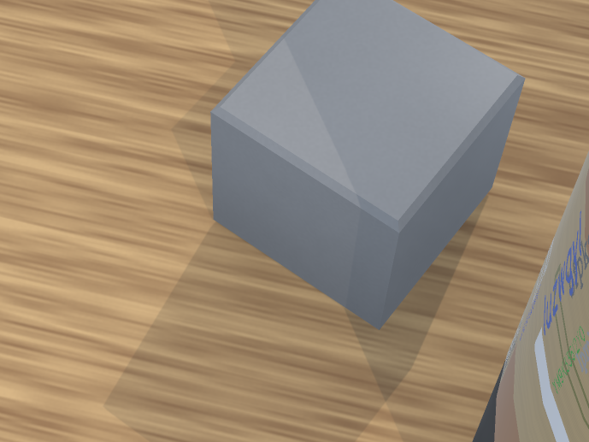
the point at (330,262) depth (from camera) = 10.4 inches
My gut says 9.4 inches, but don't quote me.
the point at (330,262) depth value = 10.4 inches
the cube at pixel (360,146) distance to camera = 9.7 inches
